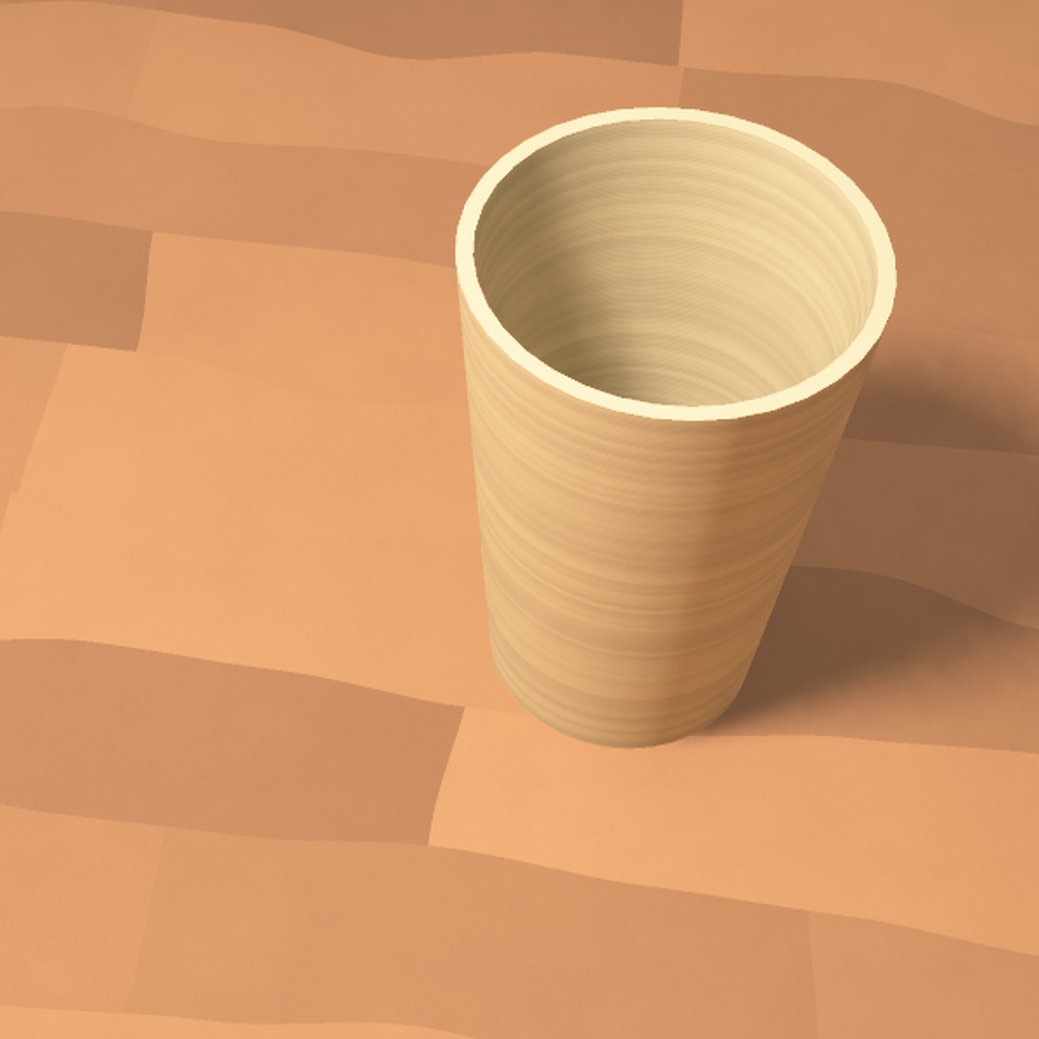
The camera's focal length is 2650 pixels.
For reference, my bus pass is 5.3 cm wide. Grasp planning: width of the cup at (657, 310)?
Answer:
6.7 cm.
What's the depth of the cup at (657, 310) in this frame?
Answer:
49.7 cm.
